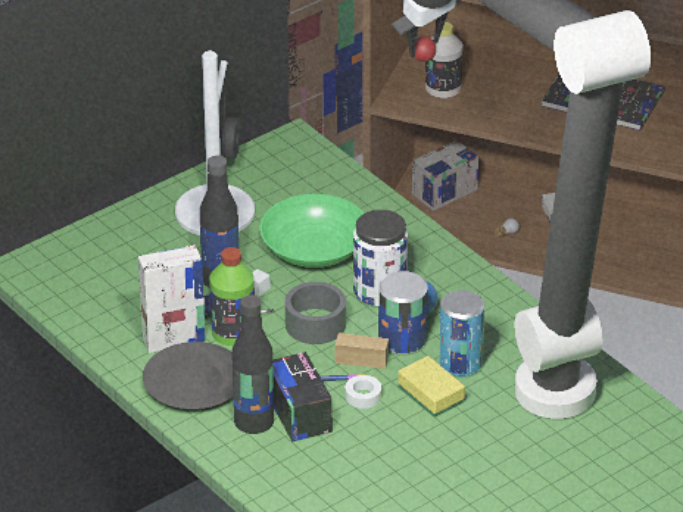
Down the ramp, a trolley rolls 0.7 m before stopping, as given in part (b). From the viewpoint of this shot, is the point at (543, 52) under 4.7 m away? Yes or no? no
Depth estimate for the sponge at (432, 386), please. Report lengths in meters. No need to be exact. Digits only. 4.9
